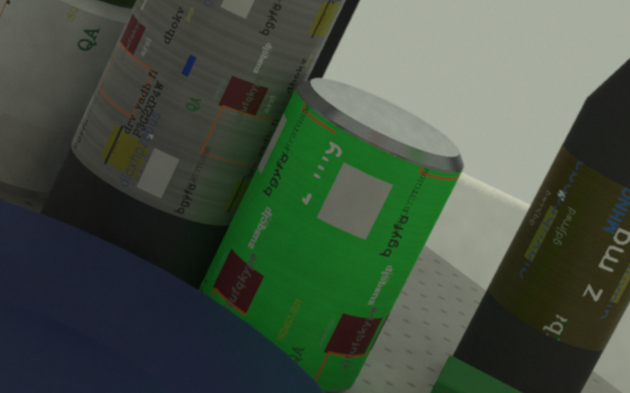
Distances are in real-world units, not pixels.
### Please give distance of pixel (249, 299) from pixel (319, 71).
around 117.7 cm

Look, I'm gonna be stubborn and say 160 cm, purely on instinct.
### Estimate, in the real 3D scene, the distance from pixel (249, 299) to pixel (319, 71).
around 117.7 cm

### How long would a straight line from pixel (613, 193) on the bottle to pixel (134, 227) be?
around 21.3 cm

